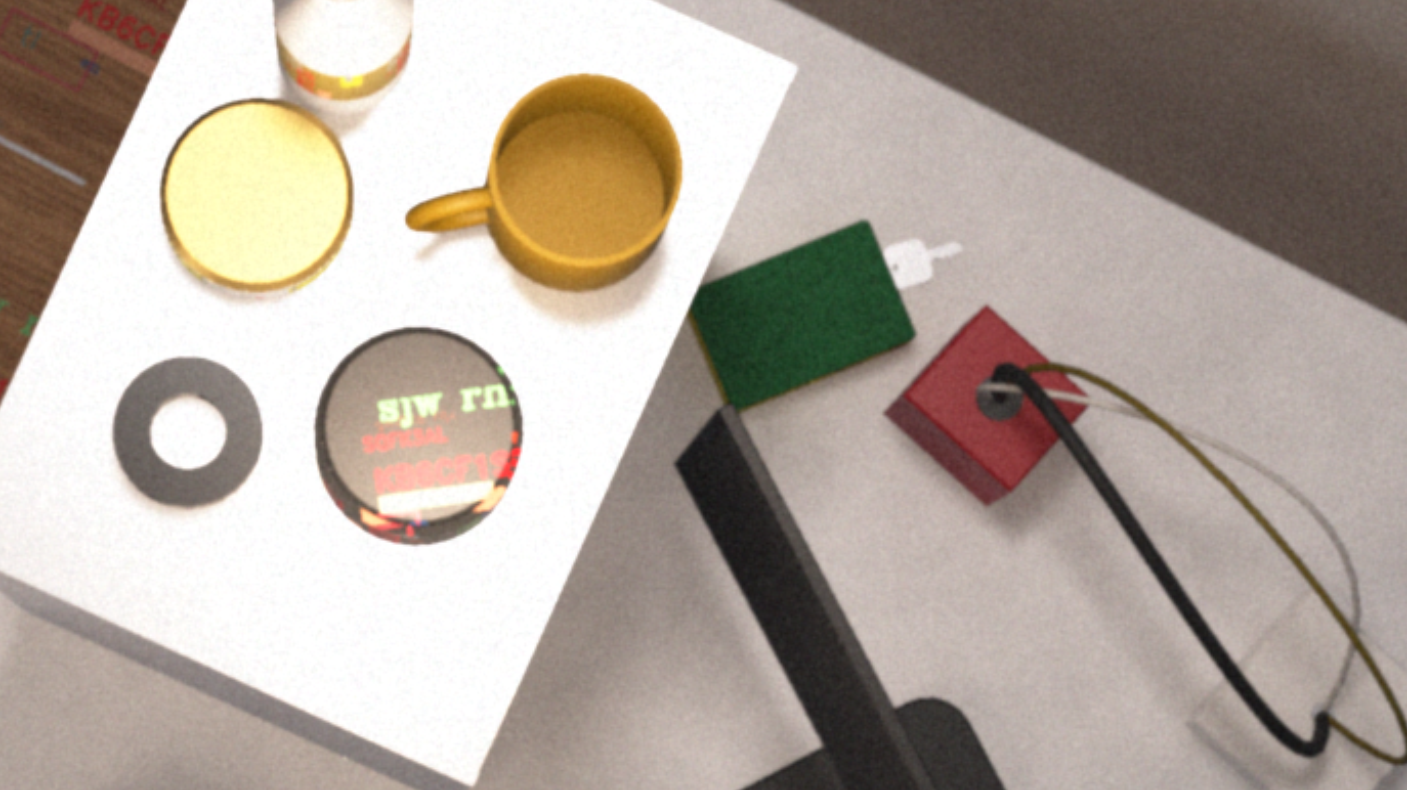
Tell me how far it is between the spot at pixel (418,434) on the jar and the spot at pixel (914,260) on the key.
Around 0.82 m.

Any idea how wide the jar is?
Around 0.09 m.

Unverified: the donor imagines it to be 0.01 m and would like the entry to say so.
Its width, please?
Around 0.09 m.

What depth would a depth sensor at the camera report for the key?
Around 3.06 m.

